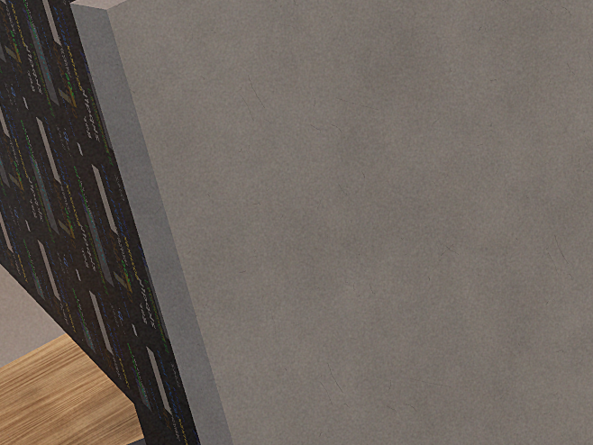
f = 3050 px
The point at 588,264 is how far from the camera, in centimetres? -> 101.7
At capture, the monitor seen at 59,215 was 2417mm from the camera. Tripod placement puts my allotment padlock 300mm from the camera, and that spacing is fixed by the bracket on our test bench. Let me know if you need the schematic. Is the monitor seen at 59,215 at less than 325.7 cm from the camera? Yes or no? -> Yes
